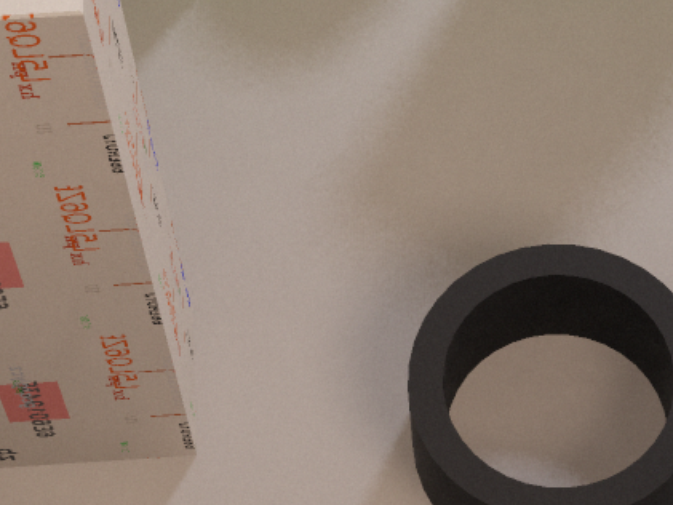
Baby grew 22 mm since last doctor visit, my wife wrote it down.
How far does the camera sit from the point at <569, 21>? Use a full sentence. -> The camera is separated from the point at <569, 21> by 1079 mm.
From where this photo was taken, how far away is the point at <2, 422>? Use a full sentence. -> The point at <2, 422> is at a depth of 978 mm.
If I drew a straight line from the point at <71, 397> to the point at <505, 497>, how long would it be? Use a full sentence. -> Measured point to point, the point at <71, 397> and the point at <505, 497> are 145 mm apart.
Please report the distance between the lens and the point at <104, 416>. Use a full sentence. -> The camera is separated from the point at <104, 416> by 977 mm.
